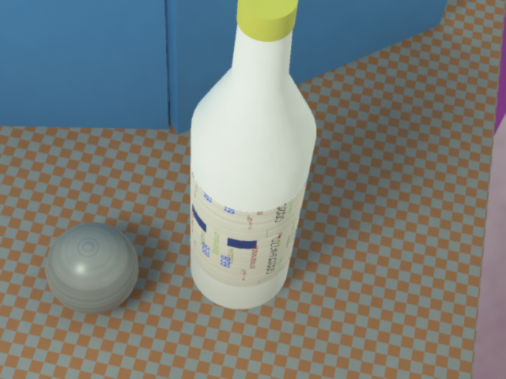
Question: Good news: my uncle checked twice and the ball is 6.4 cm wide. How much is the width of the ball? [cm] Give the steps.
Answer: Physical span = 6.4 cm, as given
Answer: 6.4 cm
